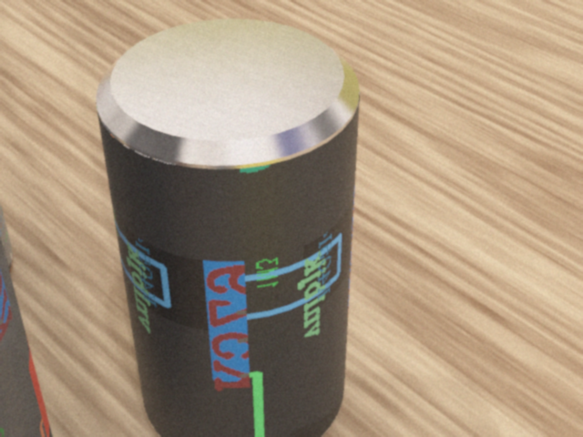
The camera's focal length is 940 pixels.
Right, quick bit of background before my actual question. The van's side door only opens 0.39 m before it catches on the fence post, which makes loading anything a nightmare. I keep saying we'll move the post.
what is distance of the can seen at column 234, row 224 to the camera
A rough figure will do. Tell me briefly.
About 0.22 m from the camera.
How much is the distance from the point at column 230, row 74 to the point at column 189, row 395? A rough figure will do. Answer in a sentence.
They're about 0.09 m apart.
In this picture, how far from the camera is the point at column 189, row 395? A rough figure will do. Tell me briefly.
Close to 0.27 m.
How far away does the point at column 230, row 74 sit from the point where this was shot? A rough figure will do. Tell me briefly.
Maybe 0.23 m.
